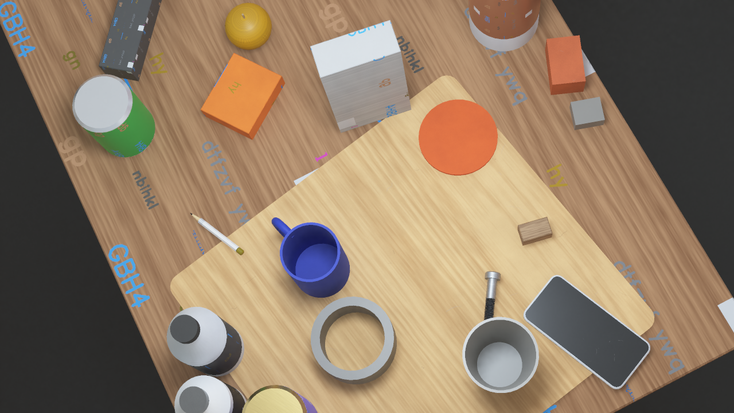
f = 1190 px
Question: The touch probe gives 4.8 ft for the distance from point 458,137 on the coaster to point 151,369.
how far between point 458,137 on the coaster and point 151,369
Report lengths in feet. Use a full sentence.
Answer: From point 458,137 on the coaster to point 151,369 it is 4.8 ft.

